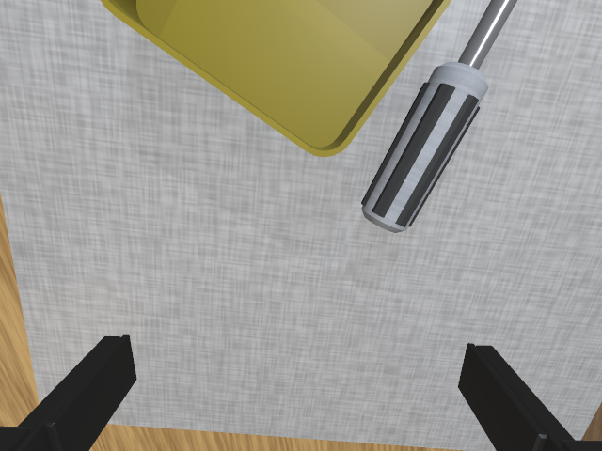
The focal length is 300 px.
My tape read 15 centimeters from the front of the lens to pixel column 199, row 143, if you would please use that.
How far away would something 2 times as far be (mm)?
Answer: Going by the figure you gave, it's 300 mm.
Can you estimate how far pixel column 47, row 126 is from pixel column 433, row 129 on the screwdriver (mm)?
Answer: The distance from pixel column 433, row 129 on the screwdriver to pixel column 47, row 126 is 179 mm.
